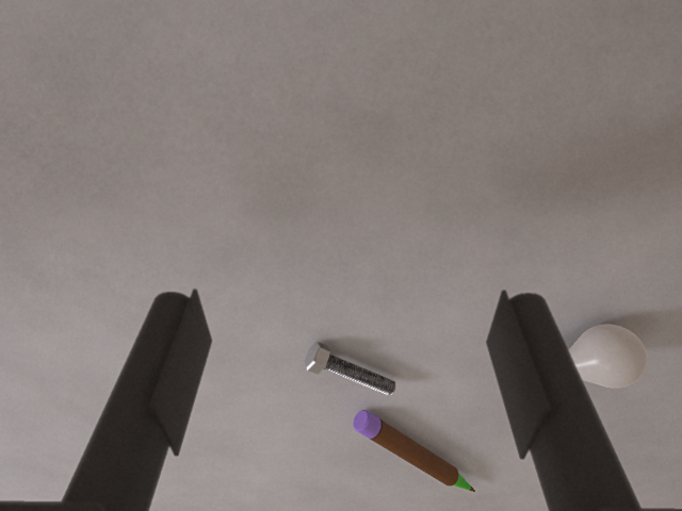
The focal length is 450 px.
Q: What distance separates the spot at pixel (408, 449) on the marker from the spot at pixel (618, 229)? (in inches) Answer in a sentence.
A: My estimate is 6.5 inches.
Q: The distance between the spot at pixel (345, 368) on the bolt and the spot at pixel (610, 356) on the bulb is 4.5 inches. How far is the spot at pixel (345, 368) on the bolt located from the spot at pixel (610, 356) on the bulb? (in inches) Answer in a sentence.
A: The answer is 4.5 inches.
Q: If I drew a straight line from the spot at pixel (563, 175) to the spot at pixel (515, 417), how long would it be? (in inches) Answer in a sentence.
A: I get 3.5 inches.
